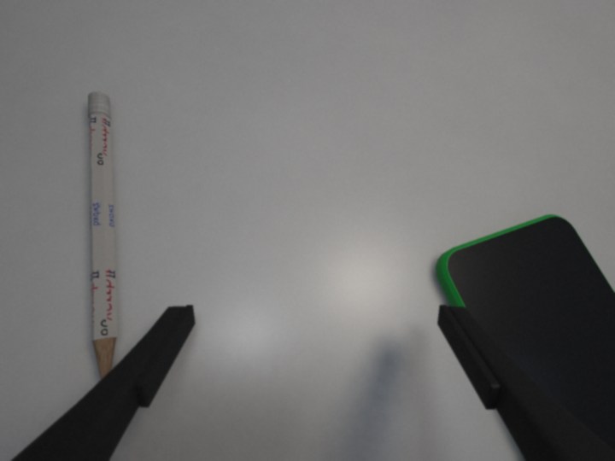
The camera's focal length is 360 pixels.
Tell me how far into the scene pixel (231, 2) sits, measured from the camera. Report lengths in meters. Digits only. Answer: 0.203
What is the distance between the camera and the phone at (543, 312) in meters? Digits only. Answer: 0.157
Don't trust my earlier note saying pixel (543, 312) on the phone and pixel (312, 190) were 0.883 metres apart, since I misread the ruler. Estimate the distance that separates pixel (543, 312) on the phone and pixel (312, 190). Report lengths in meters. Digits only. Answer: 0.113
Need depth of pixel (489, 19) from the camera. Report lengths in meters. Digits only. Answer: 0.237
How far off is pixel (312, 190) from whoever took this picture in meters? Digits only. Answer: 0.169
